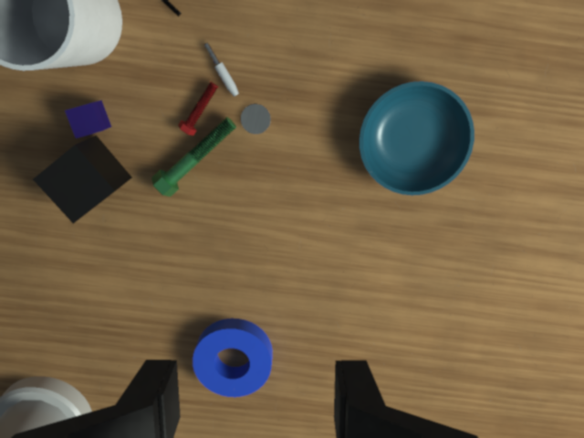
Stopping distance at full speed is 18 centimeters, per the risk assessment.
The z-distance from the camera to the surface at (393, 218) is 45 centimeters.
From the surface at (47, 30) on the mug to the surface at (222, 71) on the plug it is 13 centimeters.
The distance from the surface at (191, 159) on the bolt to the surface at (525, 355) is 35 centimeters.
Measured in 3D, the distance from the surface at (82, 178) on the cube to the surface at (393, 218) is 25 centimeters.
